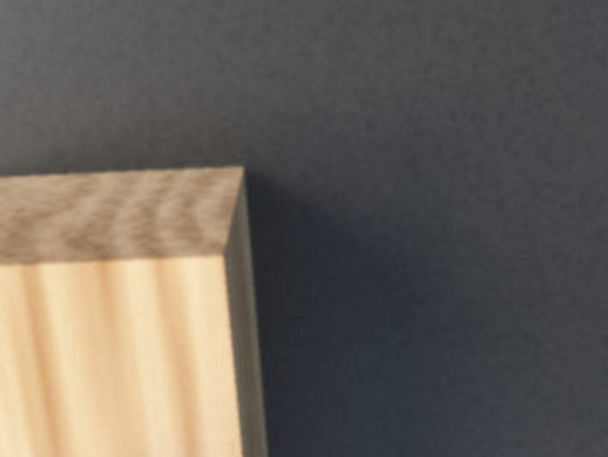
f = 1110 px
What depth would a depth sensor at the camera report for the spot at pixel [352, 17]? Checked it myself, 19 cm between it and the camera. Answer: 19 cm
